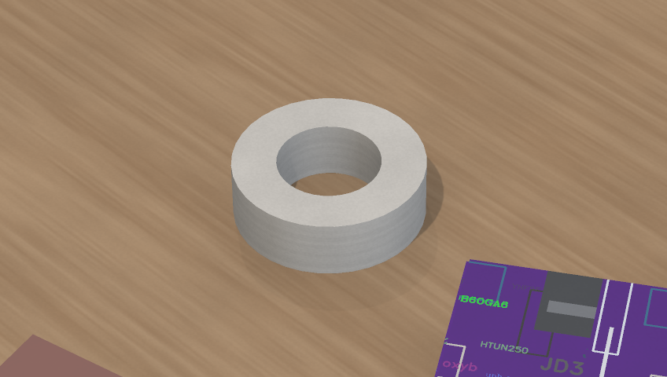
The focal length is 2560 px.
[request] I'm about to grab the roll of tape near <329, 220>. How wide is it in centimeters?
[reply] 5.8
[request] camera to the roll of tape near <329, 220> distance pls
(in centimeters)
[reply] 75.6
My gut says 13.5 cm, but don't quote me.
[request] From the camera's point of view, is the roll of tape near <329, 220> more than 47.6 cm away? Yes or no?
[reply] Yes
